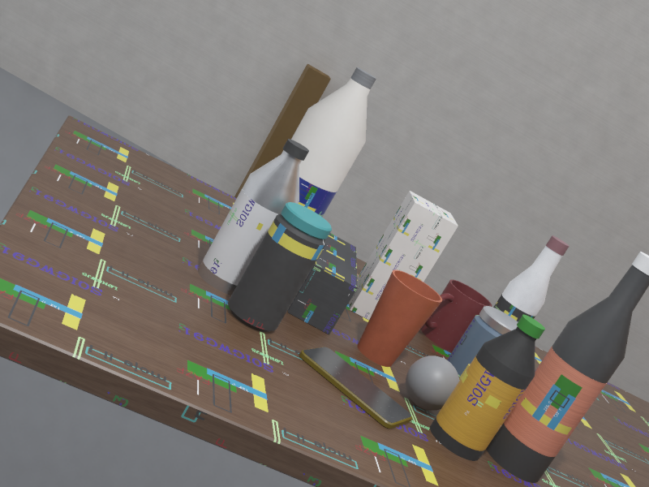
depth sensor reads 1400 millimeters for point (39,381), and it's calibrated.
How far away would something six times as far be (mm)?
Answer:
8400
